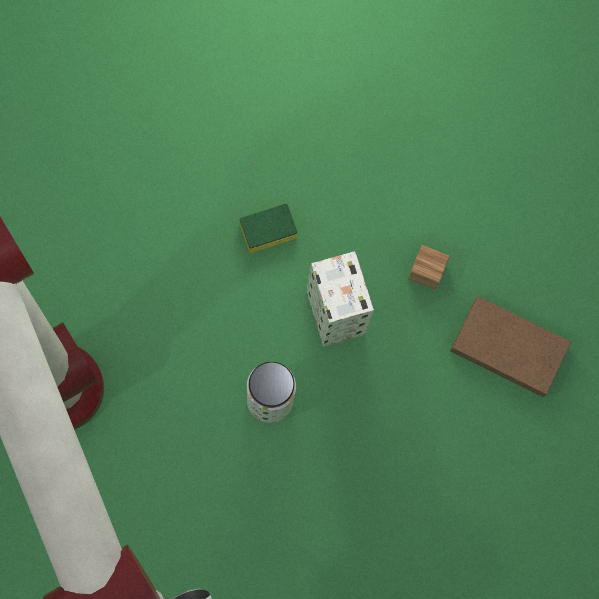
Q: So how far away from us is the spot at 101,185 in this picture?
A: 2.32 m
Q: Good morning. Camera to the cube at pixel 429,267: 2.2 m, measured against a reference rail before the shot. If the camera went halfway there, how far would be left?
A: 1.1 m
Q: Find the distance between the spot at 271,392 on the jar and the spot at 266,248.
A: 0.3 m
